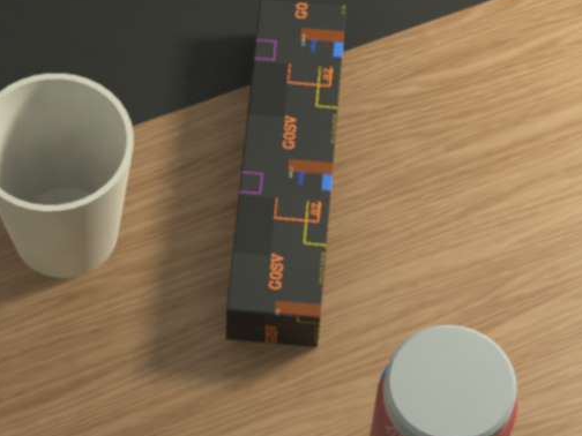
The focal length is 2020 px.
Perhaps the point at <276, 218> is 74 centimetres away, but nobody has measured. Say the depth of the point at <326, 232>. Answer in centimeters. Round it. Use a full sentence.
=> The depth at the point at <326, 232> is 101 centimetres.
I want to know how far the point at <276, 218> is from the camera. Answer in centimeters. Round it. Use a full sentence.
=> The range from the camera to the point at <276, 218> is 101 centimetres.
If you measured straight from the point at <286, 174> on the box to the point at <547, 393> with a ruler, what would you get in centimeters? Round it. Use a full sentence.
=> Measured point to point, the point at <286, 174> on the box and the point at <547, 393> are 17 centimetres apart.
